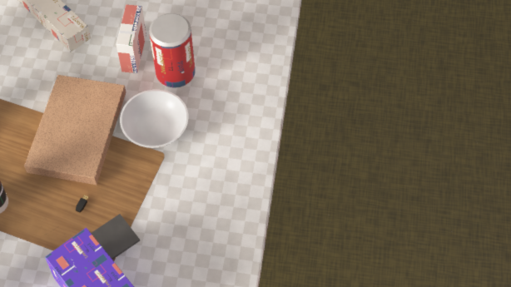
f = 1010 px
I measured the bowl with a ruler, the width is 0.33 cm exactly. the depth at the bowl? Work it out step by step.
0.33 cm can't be right, so I'll go by the picture.
True span ≈ 10.7 cm
Edges: (120, 118), (187, 118)
Apparent span = 187 - 120 = 67 px
Distance from the camera = focal length × true span / apparent span = 1010 × 10.7 / 67 = 161.3 cm
